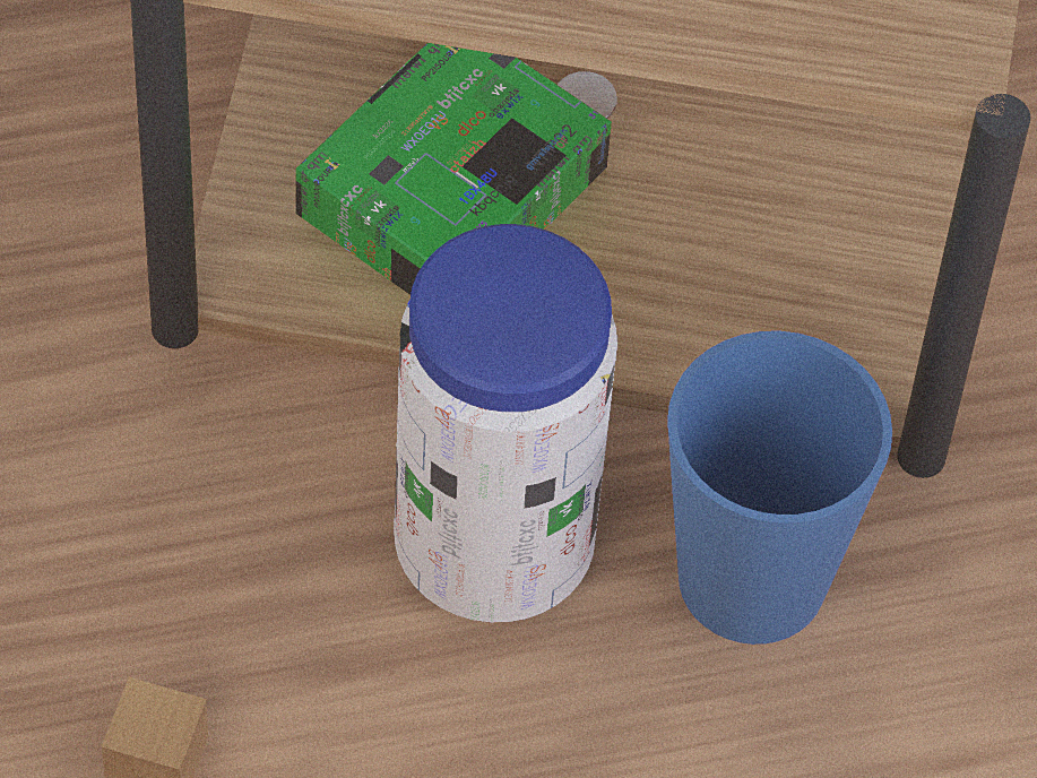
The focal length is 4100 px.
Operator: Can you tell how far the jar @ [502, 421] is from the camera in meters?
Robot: 1.27
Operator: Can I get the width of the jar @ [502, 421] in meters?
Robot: 0.07
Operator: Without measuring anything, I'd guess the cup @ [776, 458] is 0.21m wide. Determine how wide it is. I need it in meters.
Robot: 0.07
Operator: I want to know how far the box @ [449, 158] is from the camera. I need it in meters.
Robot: 1.44
